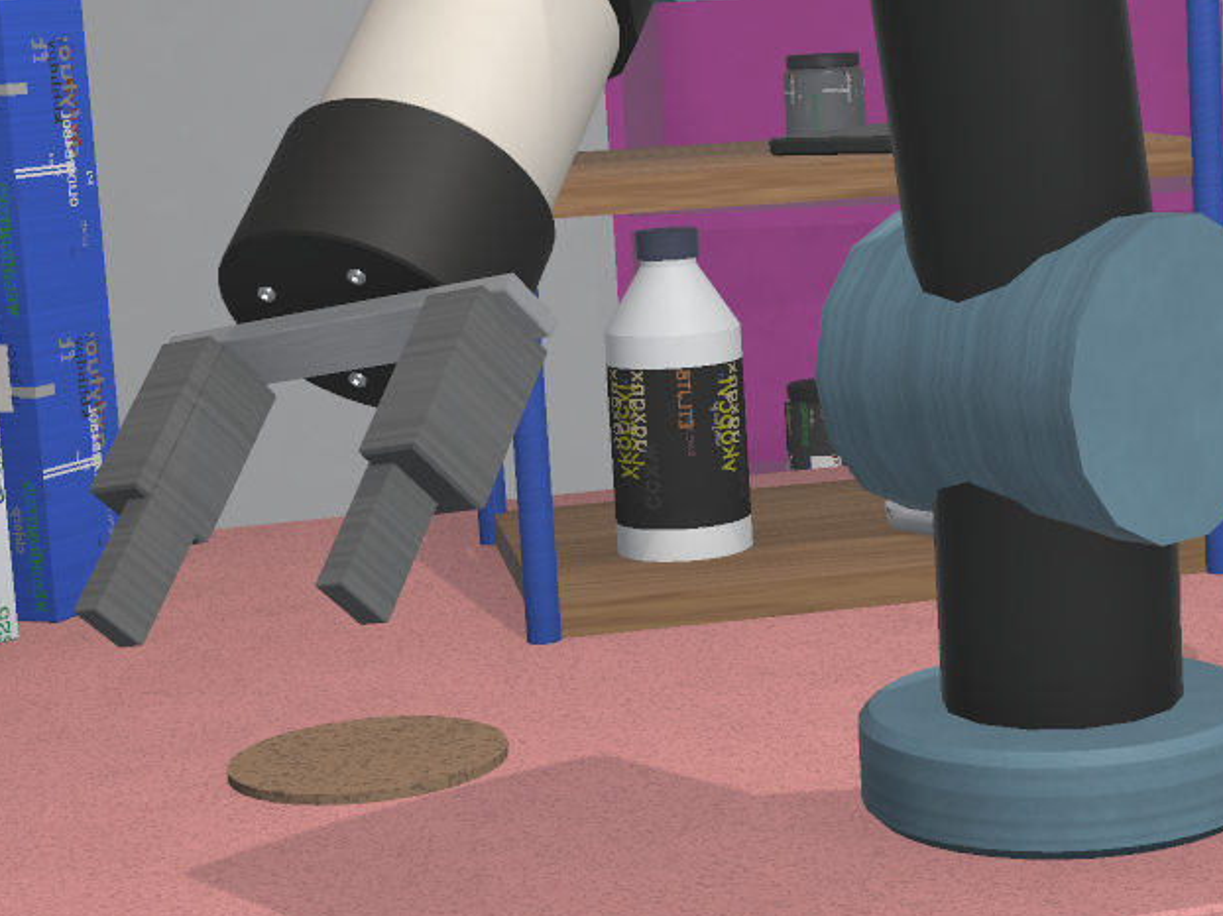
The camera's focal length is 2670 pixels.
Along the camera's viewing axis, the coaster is 0.976 metres out.
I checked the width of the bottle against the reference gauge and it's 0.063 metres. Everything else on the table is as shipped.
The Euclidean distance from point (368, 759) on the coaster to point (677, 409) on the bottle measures 0.298 metres.
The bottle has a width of 0.063 metres.
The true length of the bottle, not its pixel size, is 0.153 metres.
